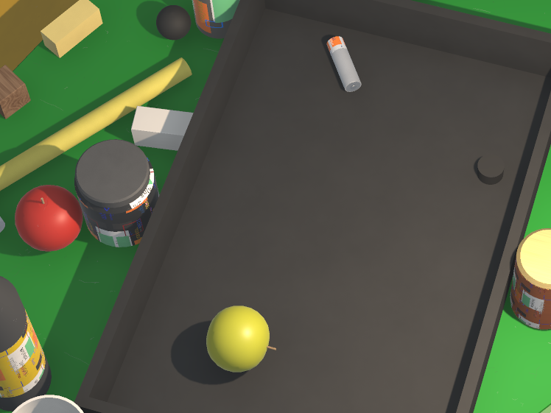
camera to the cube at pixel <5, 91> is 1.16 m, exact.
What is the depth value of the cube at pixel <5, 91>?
1.16 m.

